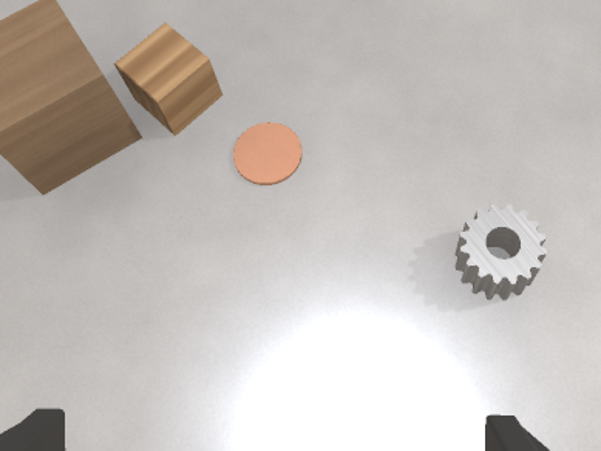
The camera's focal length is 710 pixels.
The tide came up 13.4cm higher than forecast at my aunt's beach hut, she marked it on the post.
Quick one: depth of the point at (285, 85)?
25.6cm.
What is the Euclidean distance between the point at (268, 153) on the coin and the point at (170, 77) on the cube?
4cm.
